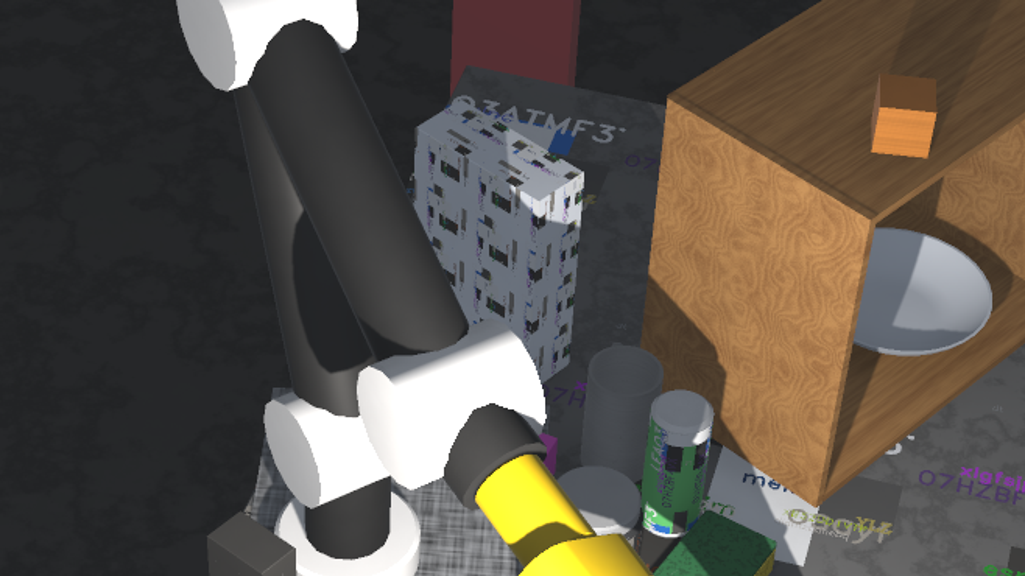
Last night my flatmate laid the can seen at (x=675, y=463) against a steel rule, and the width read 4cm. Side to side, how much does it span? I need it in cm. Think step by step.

Physical size = 4.0 cm (given)
Answer: 4.0 cm
